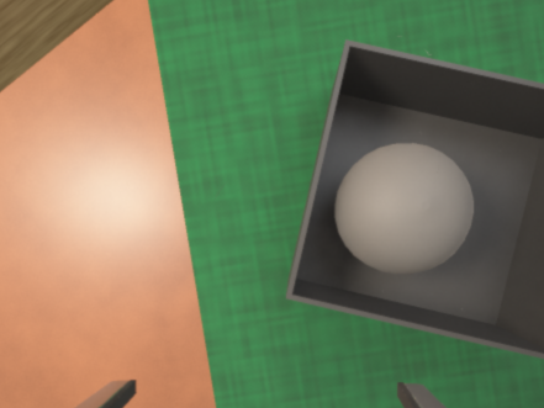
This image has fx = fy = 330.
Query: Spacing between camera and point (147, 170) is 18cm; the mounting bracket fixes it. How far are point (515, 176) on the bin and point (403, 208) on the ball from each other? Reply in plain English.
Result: 9.4cm
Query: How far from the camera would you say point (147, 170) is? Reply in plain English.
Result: It's 18cm.
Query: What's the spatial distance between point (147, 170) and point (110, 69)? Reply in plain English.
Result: It comes to 5.7cm.
